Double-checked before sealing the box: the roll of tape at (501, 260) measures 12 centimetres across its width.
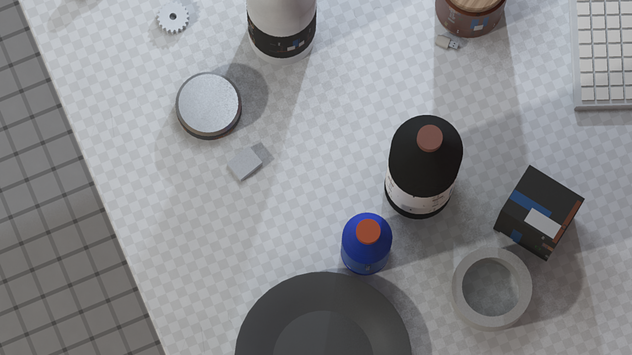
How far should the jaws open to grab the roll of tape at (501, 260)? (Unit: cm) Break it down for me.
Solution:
Real size = 12.0 cm (as stated)
So the width is 12.0 cm.
